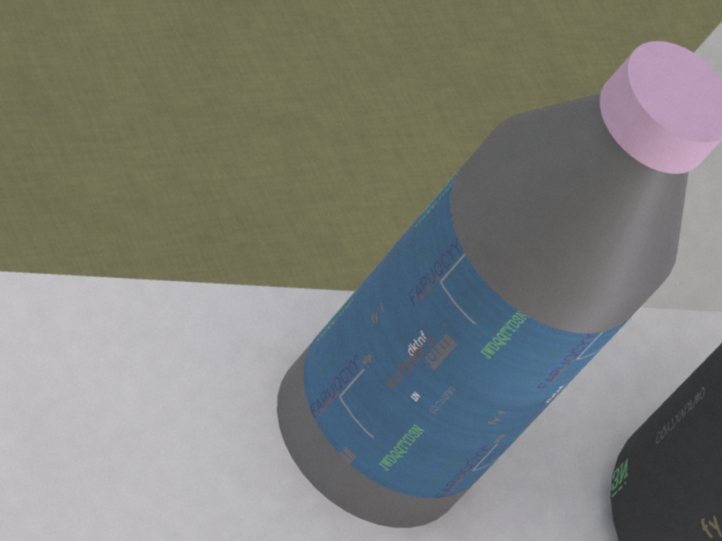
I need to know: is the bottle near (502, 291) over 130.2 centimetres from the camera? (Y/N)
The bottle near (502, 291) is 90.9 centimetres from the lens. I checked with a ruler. N
